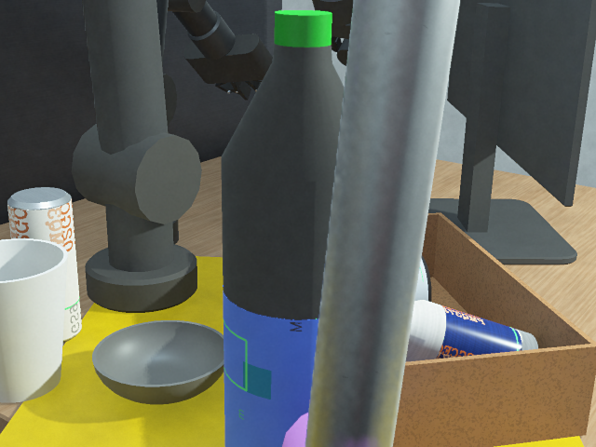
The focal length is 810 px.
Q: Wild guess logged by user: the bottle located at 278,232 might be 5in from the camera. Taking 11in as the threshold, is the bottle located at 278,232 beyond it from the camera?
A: yep
